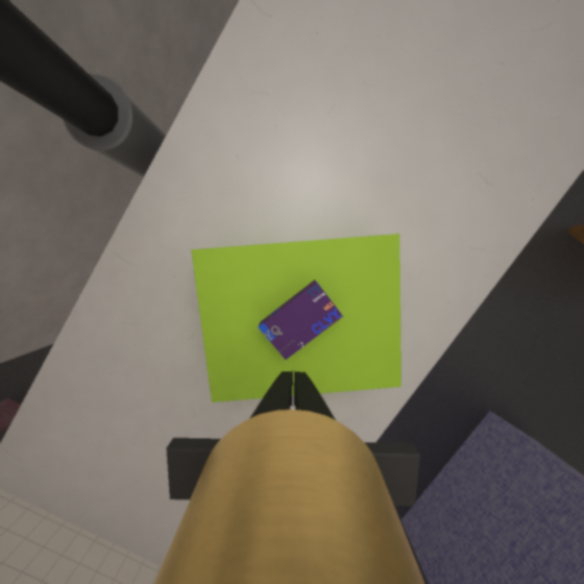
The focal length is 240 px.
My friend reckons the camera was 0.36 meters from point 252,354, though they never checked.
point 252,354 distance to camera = 0.296 meters.
